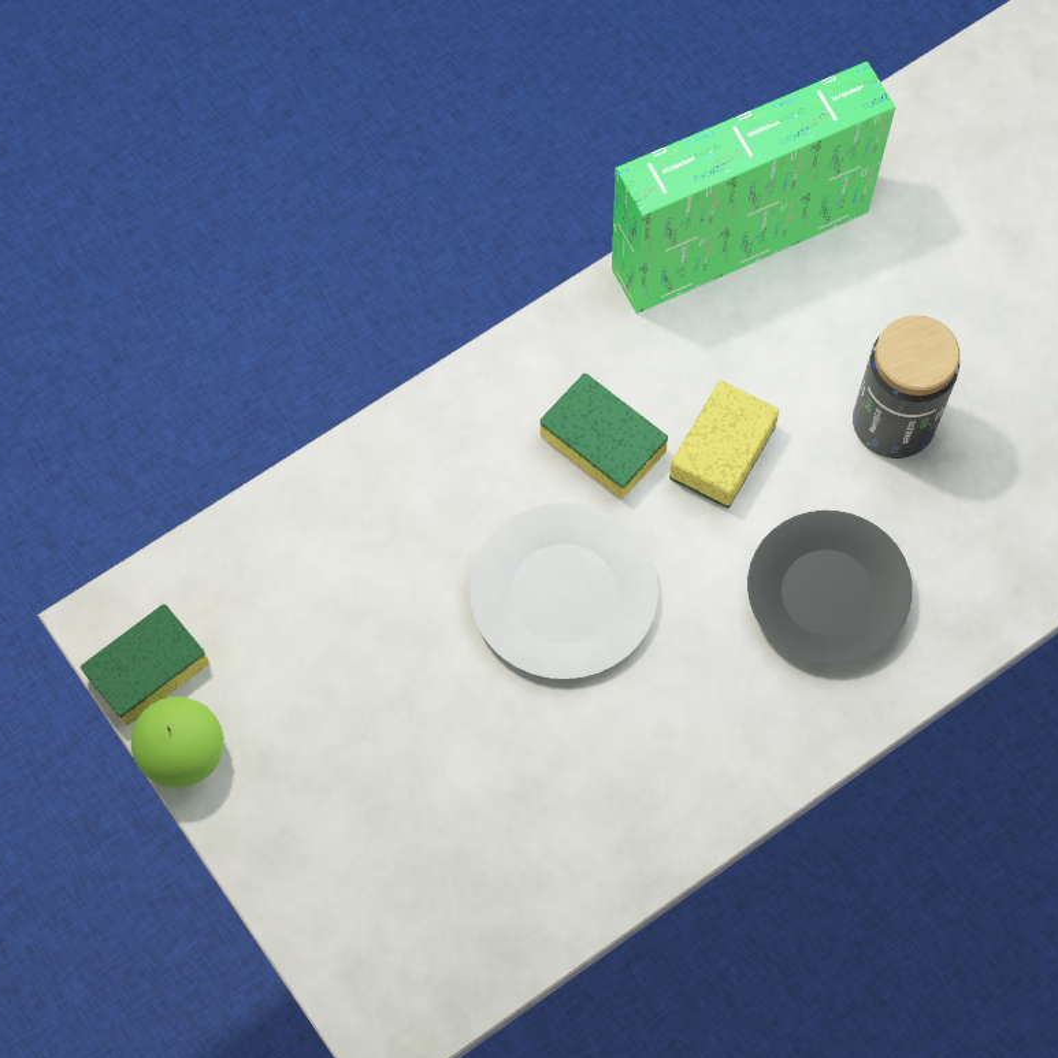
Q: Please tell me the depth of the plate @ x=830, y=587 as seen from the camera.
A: Roughly 1.91 m from the viewpoint.
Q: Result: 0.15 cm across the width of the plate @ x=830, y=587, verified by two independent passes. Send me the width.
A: It looks closer to 0.15 m, so I'd double-check that 0.15 cm.
